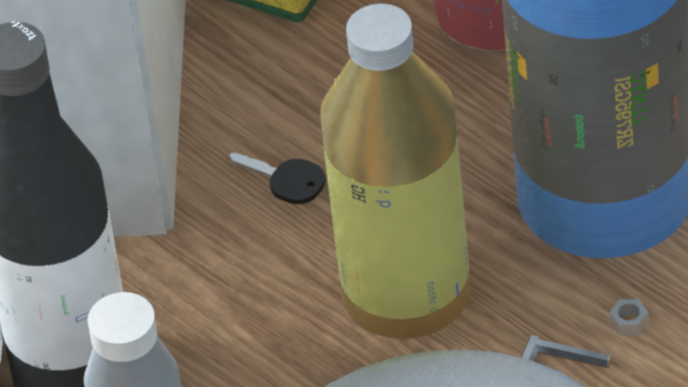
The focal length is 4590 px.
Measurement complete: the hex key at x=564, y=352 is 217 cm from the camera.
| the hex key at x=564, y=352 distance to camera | 217 cm |
